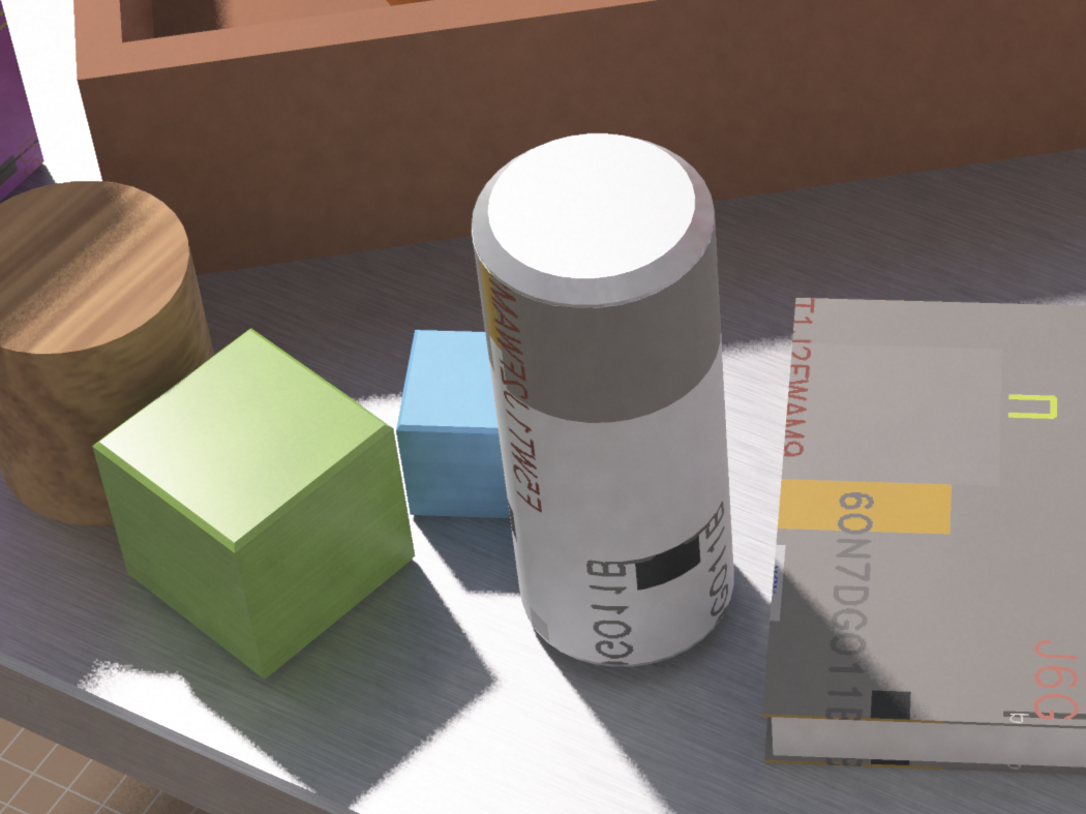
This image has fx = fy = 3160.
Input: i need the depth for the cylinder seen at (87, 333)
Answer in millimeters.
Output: About 763 millimeters
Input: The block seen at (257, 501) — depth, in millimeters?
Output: About 742 millimeters
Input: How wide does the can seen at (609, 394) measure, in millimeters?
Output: About 52 millimeters
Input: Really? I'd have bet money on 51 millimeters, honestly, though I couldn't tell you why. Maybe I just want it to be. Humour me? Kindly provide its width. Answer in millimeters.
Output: About 52 millimeters
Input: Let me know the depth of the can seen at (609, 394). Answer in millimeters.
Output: About 693 millimeters
